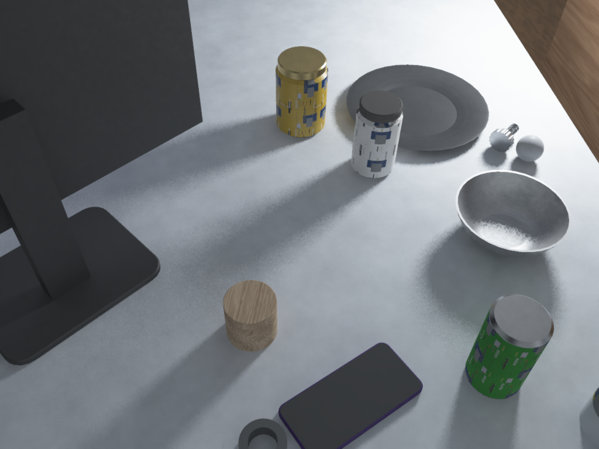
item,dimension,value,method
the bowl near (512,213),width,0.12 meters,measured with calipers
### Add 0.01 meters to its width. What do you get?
0.13 meters

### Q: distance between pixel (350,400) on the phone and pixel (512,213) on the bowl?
0.315 meters

